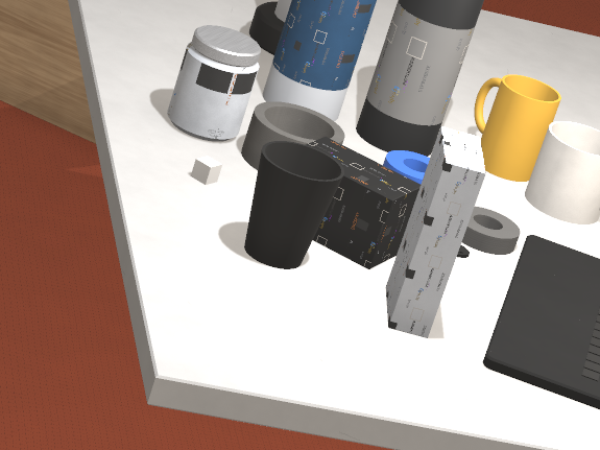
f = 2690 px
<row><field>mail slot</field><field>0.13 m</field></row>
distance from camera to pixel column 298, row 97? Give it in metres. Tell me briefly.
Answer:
2.92 m, roughly.
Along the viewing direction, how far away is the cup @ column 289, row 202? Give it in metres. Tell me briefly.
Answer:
Its depth is about 2.53 m.
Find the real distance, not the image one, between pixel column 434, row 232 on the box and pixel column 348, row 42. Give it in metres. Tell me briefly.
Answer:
approx 0.47 m
